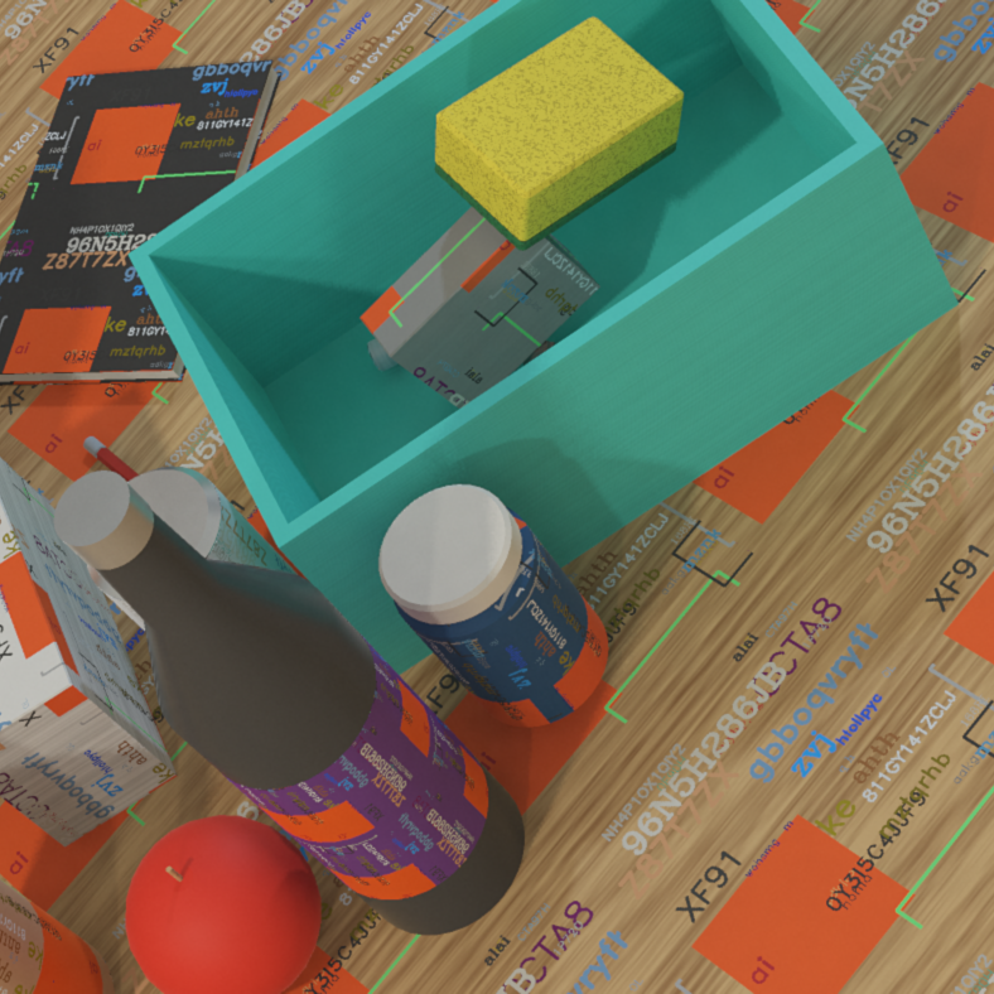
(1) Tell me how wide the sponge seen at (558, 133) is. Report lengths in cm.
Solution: 7
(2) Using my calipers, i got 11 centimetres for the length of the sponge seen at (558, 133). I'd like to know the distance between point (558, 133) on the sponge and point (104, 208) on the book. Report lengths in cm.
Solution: 37.8
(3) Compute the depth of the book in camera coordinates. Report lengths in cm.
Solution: 155.3
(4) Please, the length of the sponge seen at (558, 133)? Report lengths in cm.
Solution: 11
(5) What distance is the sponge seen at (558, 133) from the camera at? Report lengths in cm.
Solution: 126.8
